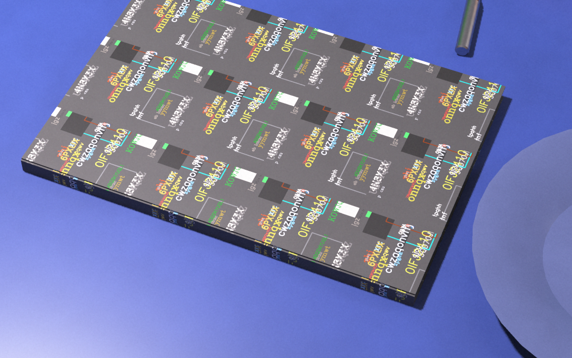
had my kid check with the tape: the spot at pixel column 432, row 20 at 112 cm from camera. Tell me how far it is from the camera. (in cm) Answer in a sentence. The distance between the lens and the spot at pixel column 432, row 20 is 112 centimeters.
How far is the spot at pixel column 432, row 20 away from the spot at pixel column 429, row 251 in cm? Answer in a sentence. From the spot at pixel column 432, row 20 to the spot at pixel column 429, row 251 it is 23.4 centimeters.
